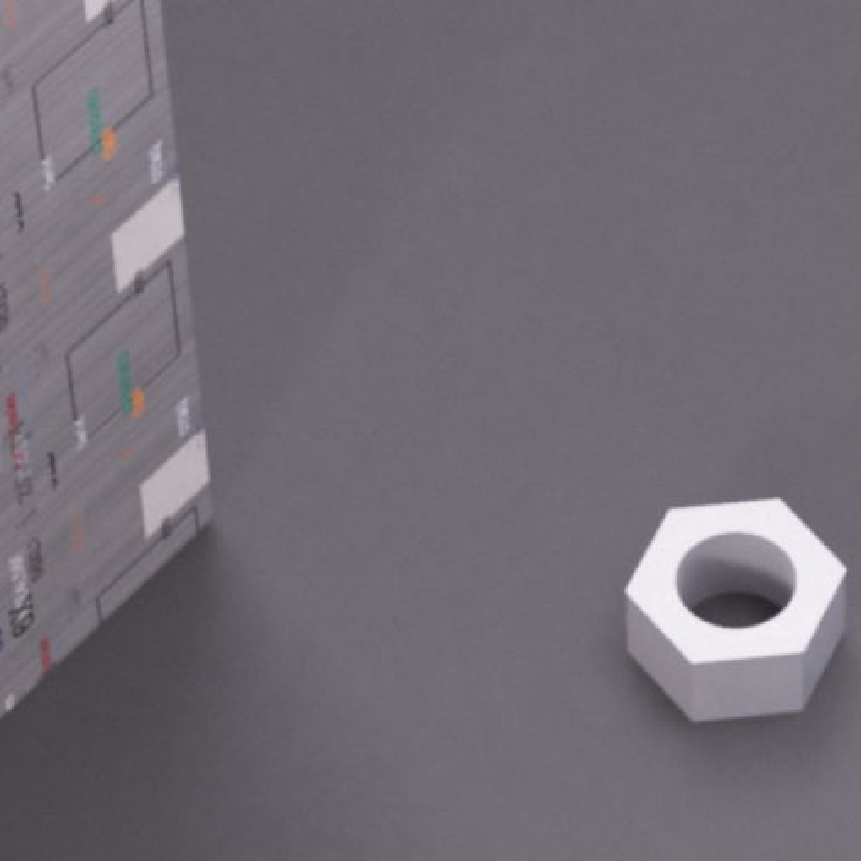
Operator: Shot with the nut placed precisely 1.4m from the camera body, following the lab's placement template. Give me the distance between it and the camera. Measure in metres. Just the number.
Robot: 1.4
